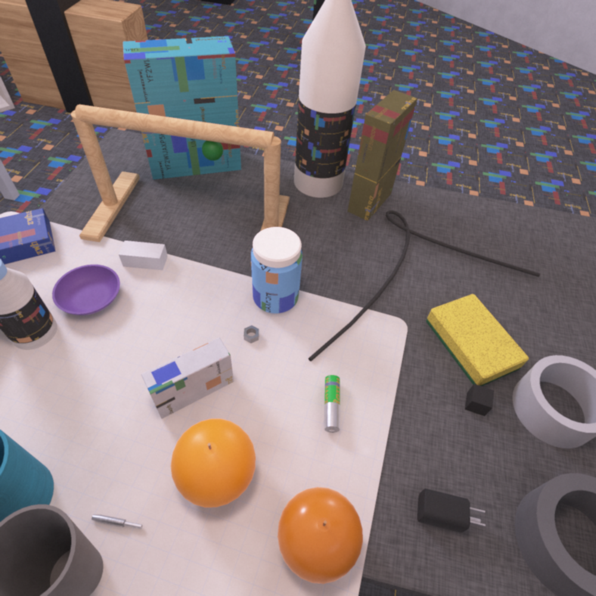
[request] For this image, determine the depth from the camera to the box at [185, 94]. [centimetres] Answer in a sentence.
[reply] The distance between the lens and the box at [185, 94] is 67.4cm.
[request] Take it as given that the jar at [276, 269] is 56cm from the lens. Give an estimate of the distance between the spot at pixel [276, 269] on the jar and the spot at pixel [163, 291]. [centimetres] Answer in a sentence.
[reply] From the spot at pixel [276, 269] on the jar to the spot at pixel [163, 291] it is 19.2cm.
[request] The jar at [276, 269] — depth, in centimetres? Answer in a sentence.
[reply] The camera sees the jar at [276, 269] at a depth of 56cm.
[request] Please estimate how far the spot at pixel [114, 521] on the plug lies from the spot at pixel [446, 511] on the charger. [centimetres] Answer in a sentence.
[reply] The distance from the spot at pixel [114, 521] on the plug to the spot at pixel [446, 511] on the charger is 34cm.
